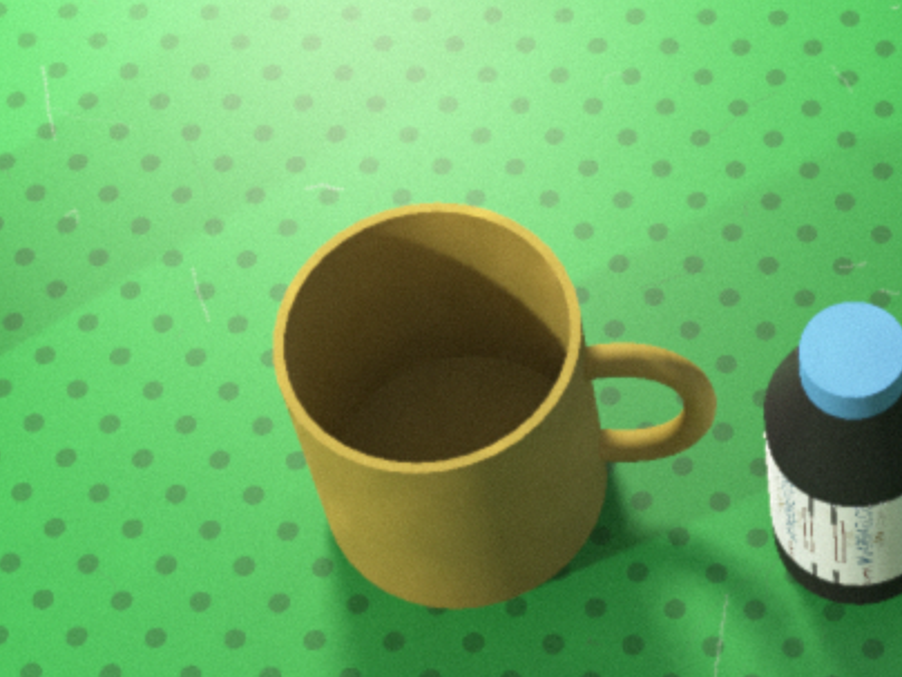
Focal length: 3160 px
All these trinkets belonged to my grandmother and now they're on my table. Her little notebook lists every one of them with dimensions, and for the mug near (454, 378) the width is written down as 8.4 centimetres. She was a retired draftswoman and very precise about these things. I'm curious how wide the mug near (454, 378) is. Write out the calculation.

Actual size = 8.4 cm (from the question)
Answer: 8.4 cm
